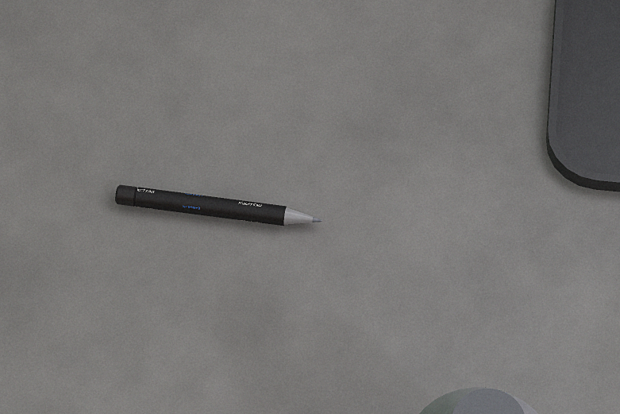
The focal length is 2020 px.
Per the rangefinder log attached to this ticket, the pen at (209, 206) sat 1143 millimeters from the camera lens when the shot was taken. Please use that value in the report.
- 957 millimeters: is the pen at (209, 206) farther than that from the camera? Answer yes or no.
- Yes.
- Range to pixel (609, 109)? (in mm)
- Around 1178 millimeters.
